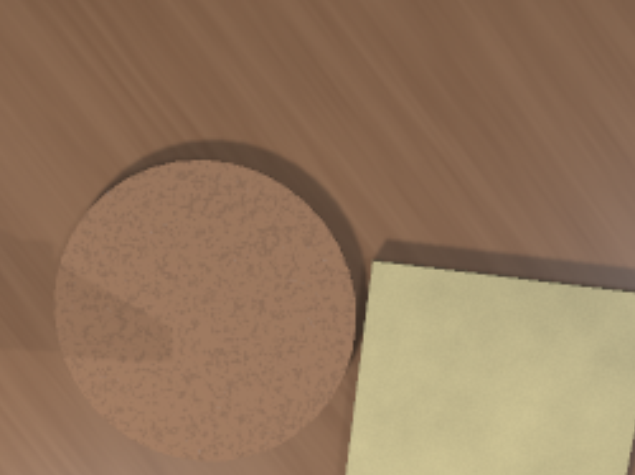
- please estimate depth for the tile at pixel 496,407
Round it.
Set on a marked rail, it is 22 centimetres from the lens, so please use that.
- 22 centimetres
